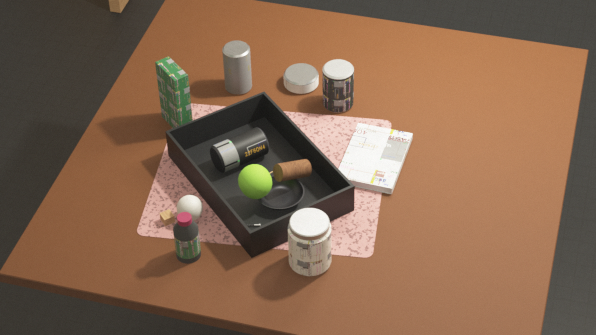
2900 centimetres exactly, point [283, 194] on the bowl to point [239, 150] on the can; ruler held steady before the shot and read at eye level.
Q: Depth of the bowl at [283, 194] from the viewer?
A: approx. 267 centimetres
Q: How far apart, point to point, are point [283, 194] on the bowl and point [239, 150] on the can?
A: That 2900 centimetres doesn't fit this picture. I'd estimate 14 centimetres.
